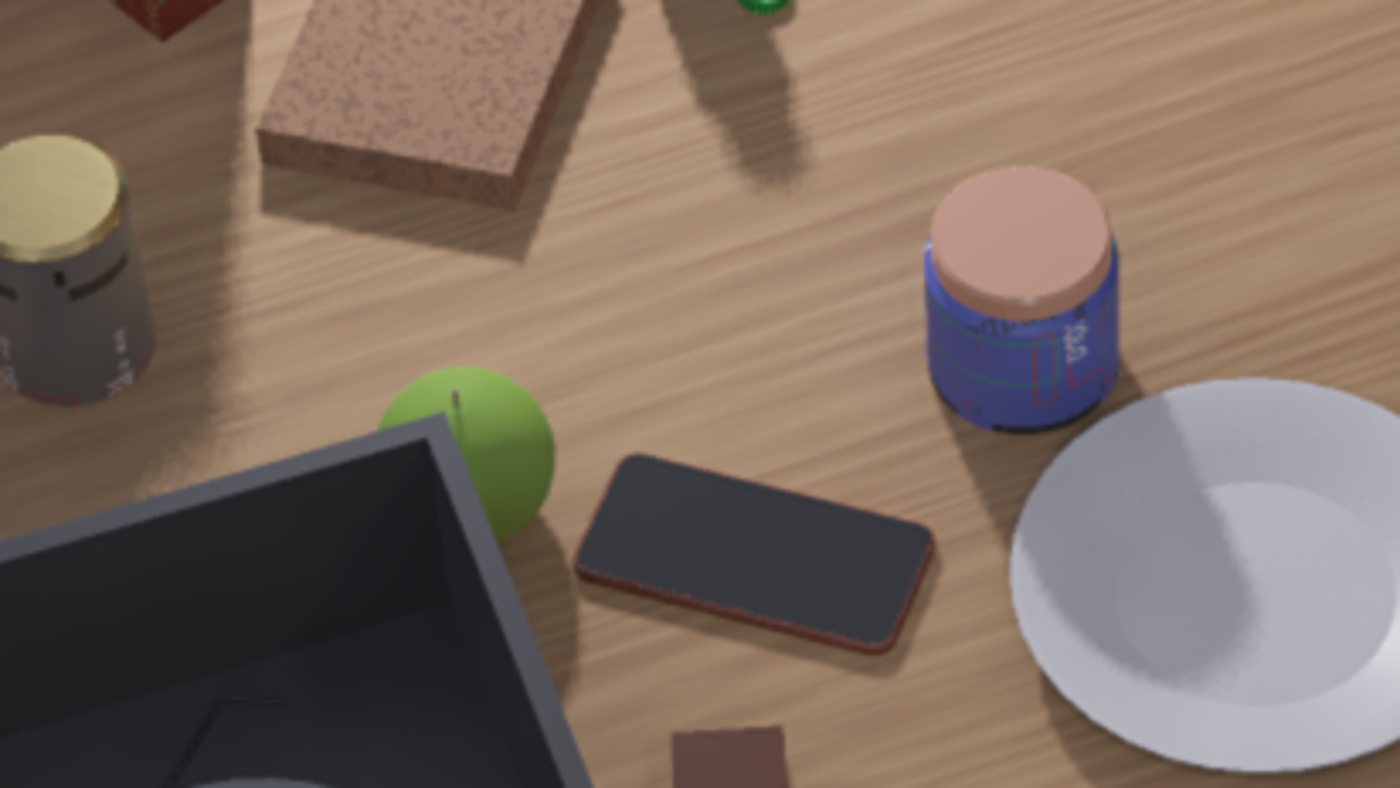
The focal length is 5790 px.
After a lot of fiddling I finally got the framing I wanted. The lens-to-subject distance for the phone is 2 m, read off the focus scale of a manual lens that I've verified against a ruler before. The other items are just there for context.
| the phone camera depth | 2 m |
